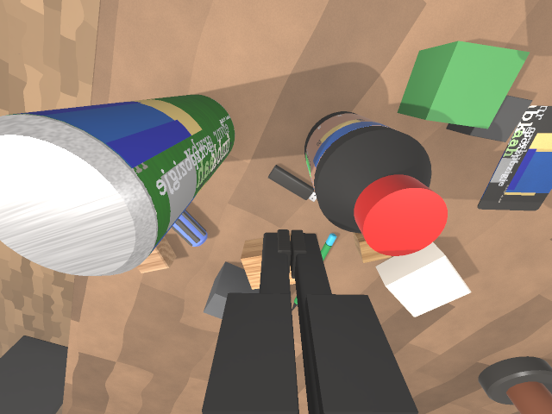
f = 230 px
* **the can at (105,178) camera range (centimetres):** 5.8
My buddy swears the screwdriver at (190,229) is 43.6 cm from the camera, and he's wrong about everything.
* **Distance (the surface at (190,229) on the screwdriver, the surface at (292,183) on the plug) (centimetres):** 10.2
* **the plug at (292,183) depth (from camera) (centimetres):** 19.4
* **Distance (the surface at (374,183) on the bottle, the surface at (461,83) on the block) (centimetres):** 9.6
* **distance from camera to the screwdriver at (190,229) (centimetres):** 20.7
